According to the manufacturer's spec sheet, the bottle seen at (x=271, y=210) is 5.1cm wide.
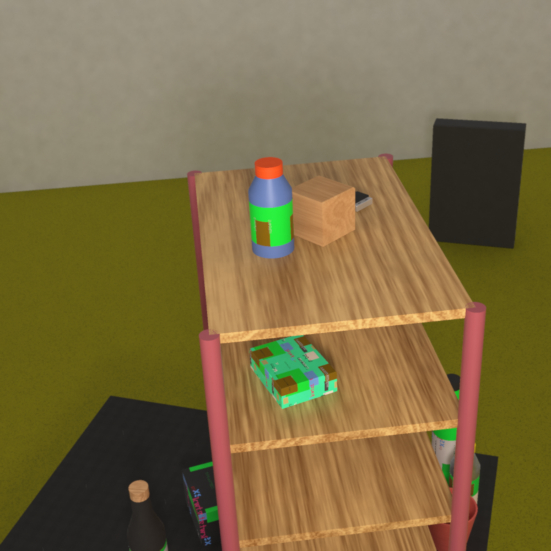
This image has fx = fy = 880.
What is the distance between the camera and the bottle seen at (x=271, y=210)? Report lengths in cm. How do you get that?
Actual size = 5.1 cm (as stated)
Endpoints: (249, 209), (292, 206)
Apparent size = √((292 - 249)² + (209 - 206)²) = 43 px
Depth = focal length · actual size / apparent size = 880 · 5.1 / 43 = 104.4 cm
